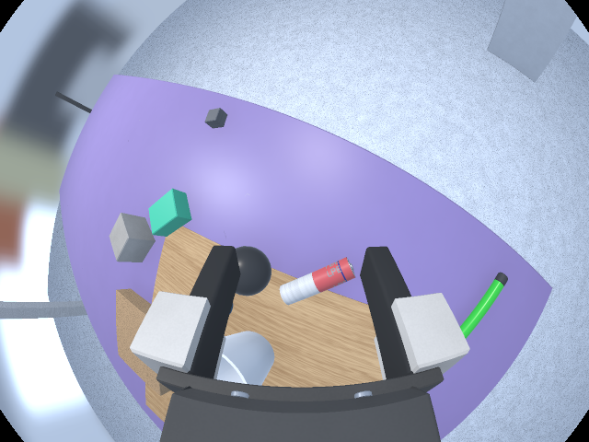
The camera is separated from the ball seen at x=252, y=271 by 184 mm.
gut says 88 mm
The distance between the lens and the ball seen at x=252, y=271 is 184 mm.
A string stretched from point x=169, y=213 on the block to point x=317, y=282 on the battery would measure 199 mm.
